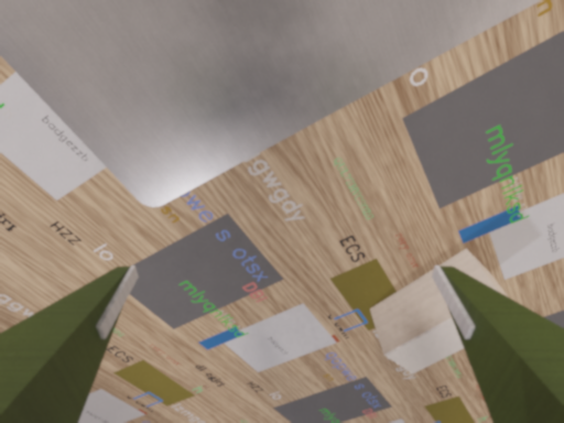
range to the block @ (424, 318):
0.212 metres
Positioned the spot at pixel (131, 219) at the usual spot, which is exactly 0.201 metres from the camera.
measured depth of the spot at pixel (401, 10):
0.144 metres
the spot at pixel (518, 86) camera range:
0.163 metres
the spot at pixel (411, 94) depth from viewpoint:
0.164 metres
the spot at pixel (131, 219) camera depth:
0.201 metres
